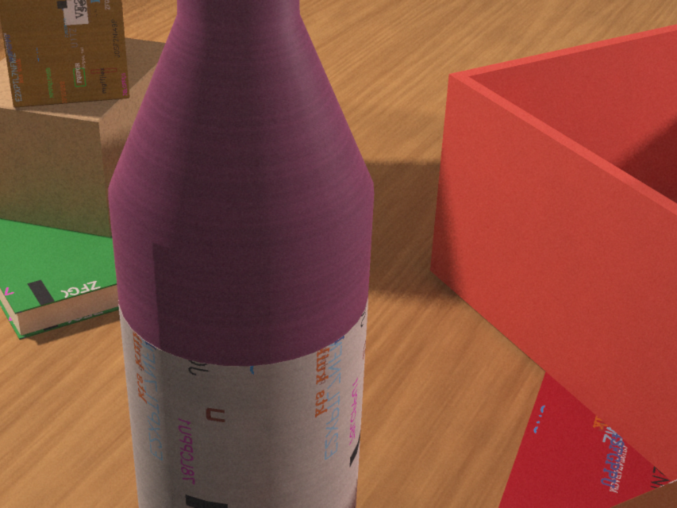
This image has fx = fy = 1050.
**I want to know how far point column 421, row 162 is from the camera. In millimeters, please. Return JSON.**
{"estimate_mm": 715}

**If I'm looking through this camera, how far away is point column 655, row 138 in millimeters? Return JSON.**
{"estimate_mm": 636}

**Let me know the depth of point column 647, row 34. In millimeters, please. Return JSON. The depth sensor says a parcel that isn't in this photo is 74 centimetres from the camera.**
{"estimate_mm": 590}

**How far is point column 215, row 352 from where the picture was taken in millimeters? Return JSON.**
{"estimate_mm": 289}

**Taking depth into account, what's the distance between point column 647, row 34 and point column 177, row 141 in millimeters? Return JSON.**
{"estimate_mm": 396}

